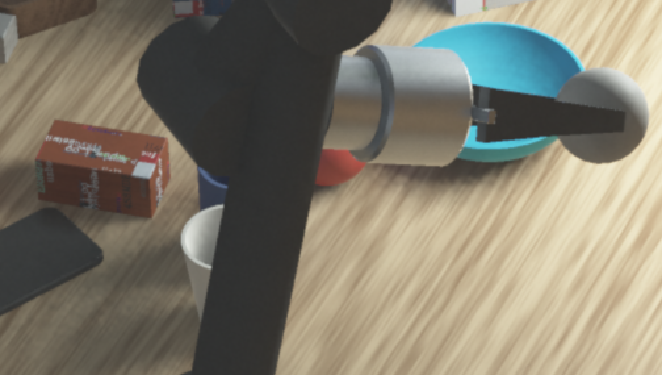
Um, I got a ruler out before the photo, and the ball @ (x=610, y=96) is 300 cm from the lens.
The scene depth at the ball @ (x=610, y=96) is 300 cm.
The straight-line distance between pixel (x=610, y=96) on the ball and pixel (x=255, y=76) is 29 cm.
